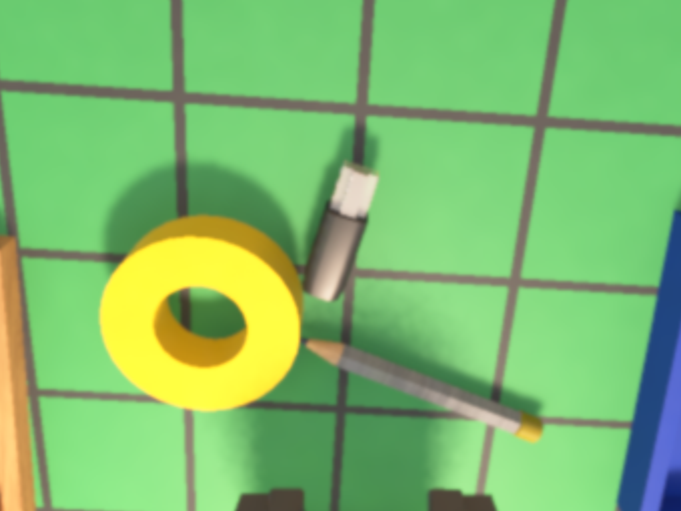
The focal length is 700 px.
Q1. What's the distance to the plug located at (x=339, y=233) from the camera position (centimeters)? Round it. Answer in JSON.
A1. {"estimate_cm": 23}

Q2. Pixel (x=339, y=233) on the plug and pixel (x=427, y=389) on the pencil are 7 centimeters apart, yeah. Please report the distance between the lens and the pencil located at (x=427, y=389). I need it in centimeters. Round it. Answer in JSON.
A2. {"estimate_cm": 25}

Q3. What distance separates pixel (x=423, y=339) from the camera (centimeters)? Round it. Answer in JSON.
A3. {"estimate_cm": 25}

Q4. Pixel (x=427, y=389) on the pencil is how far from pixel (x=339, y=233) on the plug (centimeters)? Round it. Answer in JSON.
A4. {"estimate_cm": 7}

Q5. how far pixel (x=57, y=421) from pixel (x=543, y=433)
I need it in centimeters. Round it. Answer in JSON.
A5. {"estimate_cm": 19}

